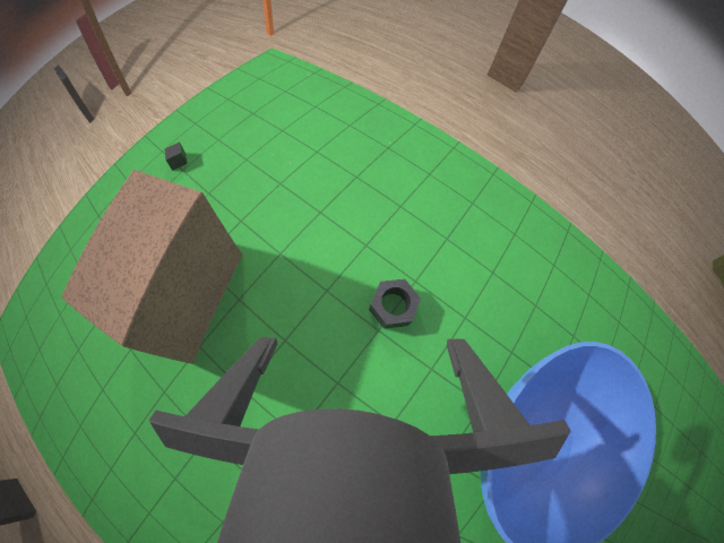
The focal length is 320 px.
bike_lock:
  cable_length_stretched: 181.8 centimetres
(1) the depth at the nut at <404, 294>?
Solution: around 23.6 centimetres
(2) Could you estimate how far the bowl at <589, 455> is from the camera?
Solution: around 18.9 centimetres
